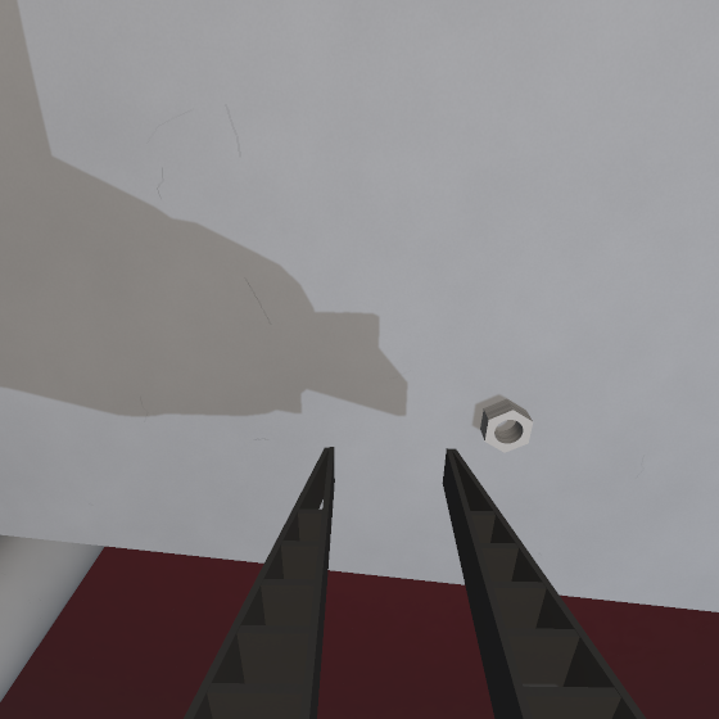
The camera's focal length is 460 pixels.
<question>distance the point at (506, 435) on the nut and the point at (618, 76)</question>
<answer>11.8 cm.</answer>
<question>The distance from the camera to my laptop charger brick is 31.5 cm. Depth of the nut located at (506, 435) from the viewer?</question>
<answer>17.5 cm.</answer>
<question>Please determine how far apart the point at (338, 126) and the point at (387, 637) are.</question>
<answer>167.2 cm.</answer>
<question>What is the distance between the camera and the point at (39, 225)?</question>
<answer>15 cm.</answer>
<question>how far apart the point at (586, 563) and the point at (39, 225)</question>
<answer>25.1 cm.</answer>
